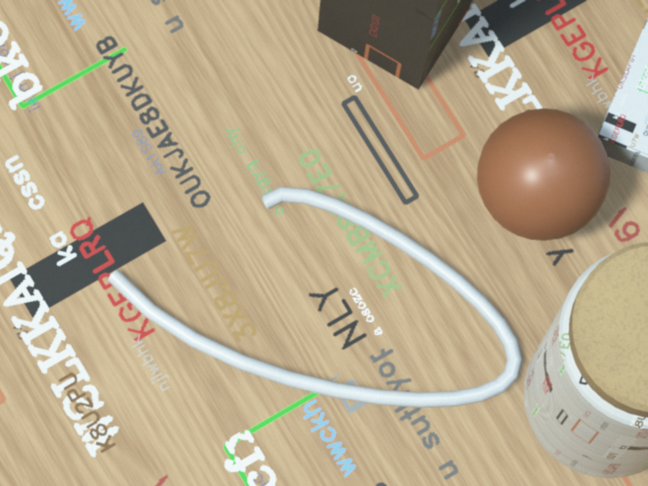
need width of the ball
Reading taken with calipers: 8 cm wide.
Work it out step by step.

Real size ≈ 8.0 cm (given)
There's nothing to calculate: the width is 8.0 cm.
